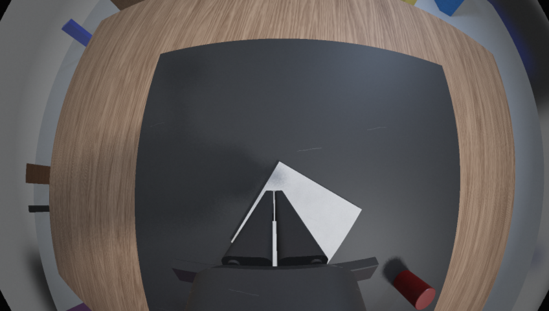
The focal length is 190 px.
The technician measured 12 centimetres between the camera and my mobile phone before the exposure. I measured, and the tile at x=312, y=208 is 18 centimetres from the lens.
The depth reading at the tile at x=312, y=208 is 18 centimetres.
